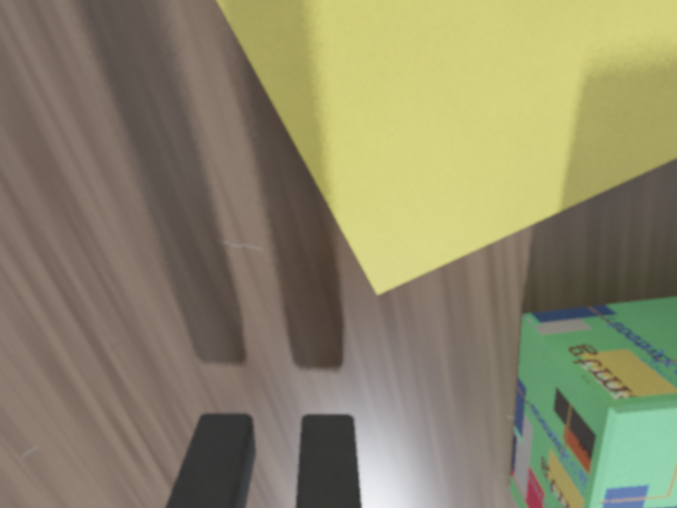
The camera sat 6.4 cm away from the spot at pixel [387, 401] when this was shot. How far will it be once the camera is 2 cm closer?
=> 4.4 cm
